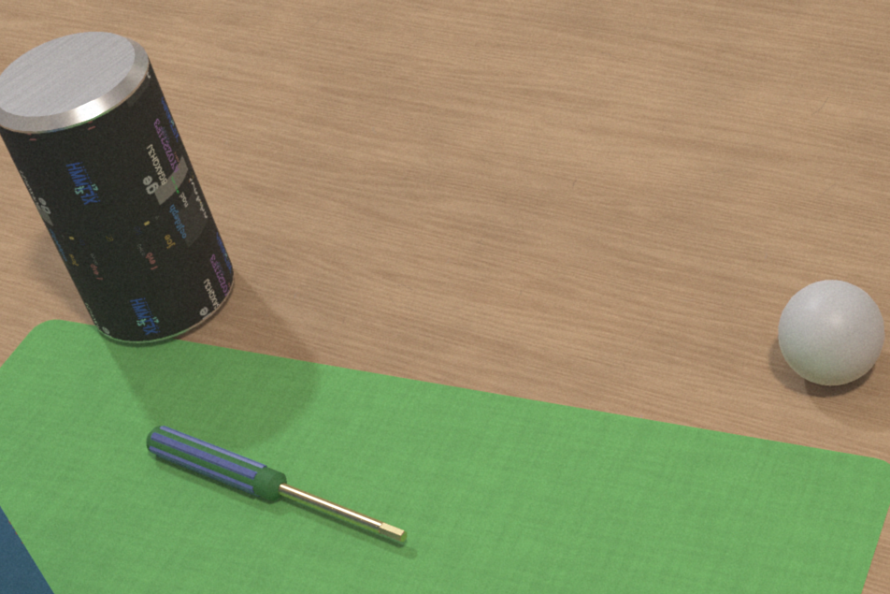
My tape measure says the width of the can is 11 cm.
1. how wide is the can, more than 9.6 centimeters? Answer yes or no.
yes
